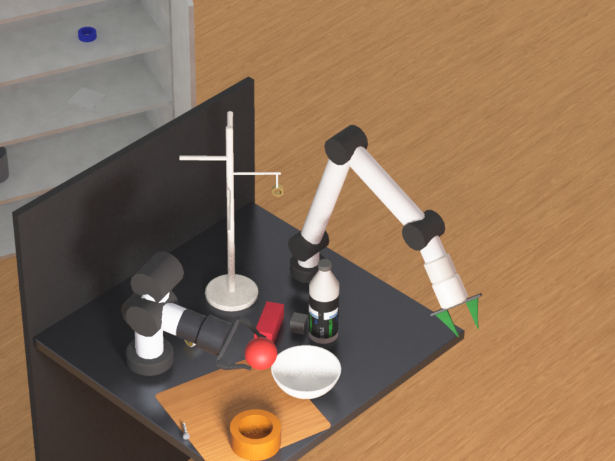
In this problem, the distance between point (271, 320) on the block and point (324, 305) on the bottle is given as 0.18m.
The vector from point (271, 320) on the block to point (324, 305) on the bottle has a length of 0.18m.
